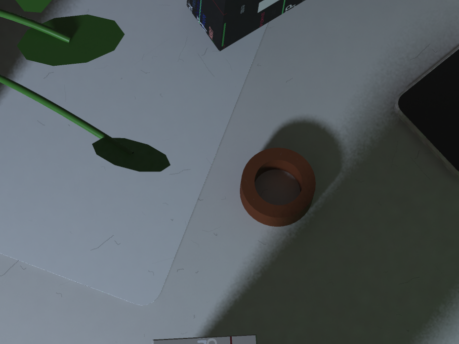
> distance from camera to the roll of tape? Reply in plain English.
The roll of tape is at a depth of 1.43 m.
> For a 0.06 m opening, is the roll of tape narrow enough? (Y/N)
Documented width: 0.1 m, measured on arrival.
N
